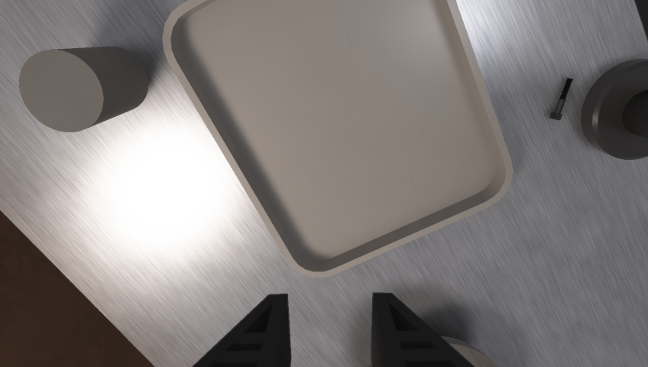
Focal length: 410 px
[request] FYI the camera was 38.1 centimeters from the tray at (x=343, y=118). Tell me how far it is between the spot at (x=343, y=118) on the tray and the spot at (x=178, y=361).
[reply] 33.6 centimeters
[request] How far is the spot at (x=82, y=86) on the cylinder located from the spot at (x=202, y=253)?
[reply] 20.4 centimeters
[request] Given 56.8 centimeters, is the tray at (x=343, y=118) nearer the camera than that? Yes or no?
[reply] yes
